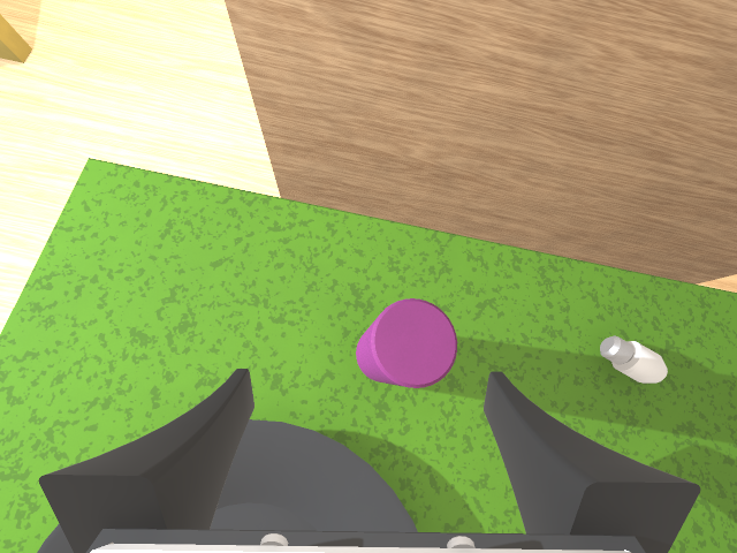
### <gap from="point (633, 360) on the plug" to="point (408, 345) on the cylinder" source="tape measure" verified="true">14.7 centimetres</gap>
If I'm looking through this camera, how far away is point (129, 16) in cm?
93.5

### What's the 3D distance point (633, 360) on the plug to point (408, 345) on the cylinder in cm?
14.7

